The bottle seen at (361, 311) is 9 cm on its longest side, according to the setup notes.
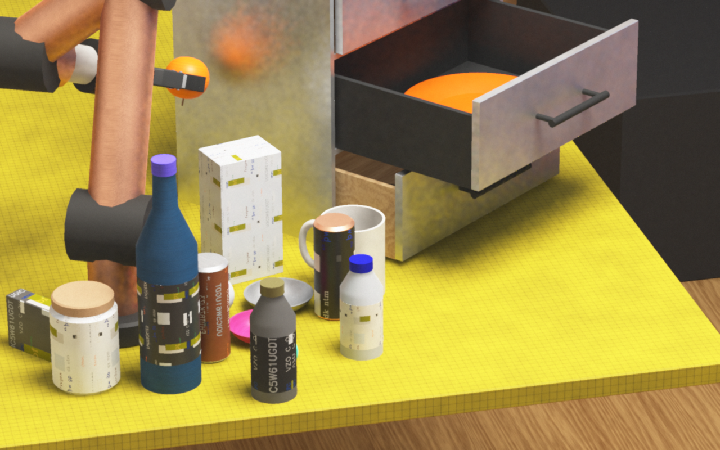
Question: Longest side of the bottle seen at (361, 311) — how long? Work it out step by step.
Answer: Physical size ≈ 9.0 cm, as given
Answer: 9.0 cm
